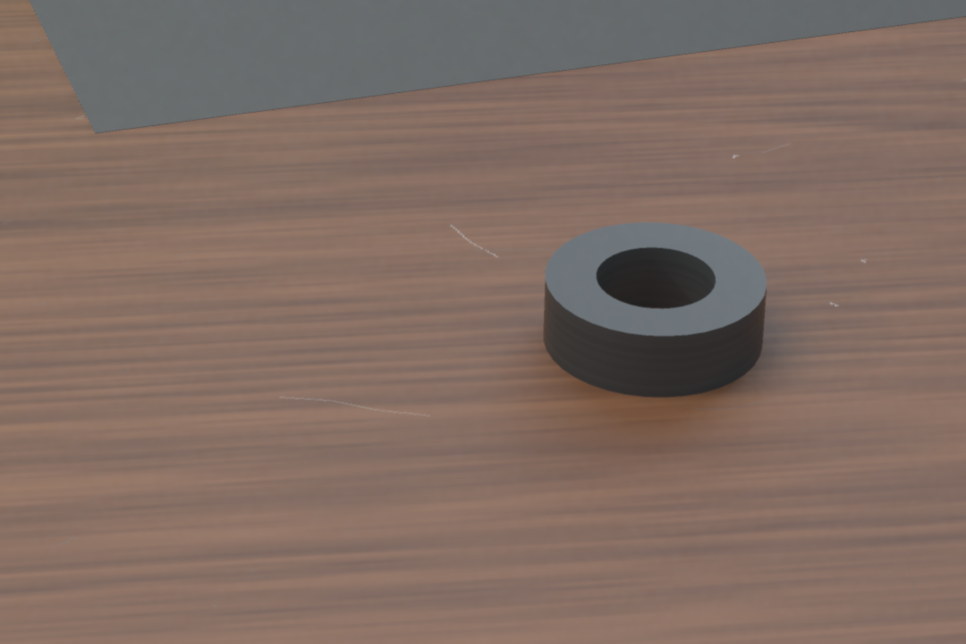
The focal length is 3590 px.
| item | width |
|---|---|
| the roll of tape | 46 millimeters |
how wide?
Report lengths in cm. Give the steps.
True size ≈ 4.6 cm, as given
So the width is 4.6 cm.
